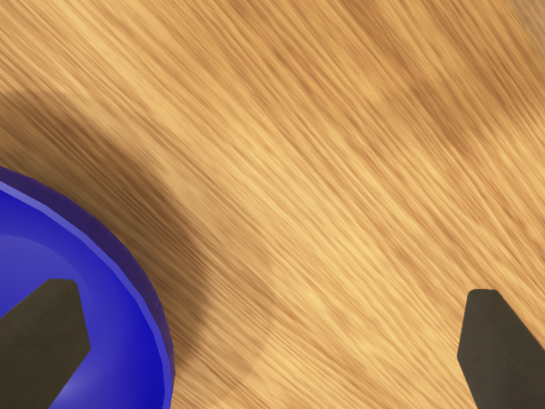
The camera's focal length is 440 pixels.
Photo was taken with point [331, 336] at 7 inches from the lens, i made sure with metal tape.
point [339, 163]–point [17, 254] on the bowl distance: 5 inches.
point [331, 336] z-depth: 7 inches.
